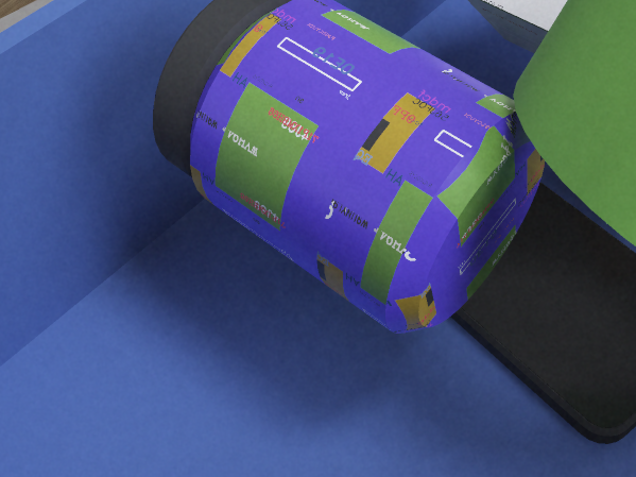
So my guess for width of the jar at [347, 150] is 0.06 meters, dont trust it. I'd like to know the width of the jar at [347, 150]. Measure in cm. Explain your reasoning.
Depth ≈ 26.9 cm
Opposite edges: (271, 244), (413, 44)
Size in pixels = sqrt((413 - 271)^2 + (244 - 44)^2) = 245 px
Focal length ≈ 990 px
Actual size = depth * size in pixels / focal length = 26.9 * 245 / 990 = 6.7 cm
